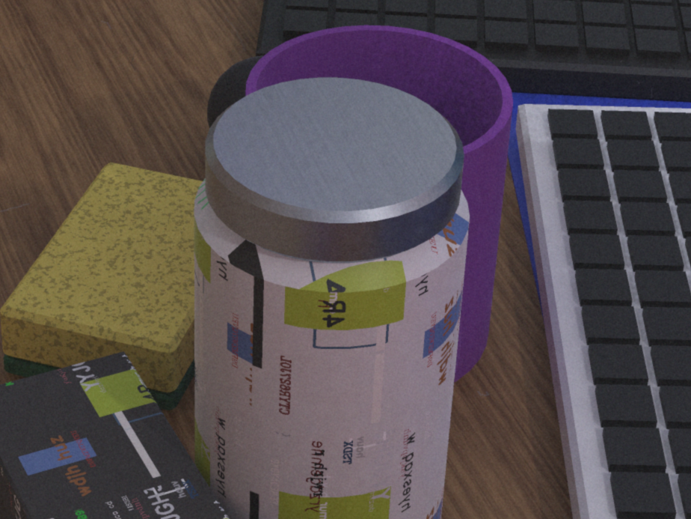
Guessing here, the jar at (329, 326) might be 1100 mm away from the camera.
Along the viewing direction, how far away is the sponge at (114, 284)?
approx. 614 mm
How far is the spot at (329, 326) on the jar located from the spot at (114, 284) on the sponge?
approx. 151 mm
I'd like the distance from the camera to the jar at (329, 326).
approx. 479 mm
